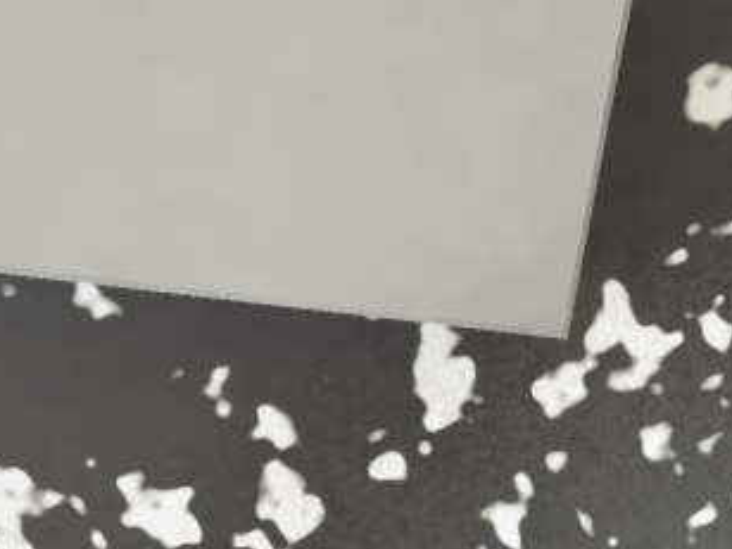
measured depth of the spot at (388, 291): 9 cm
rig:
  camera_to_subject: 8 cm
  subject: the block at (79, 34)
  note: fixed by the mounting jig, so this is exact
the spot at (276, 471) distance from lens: 11 cm
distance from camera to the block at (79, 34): 8 cm
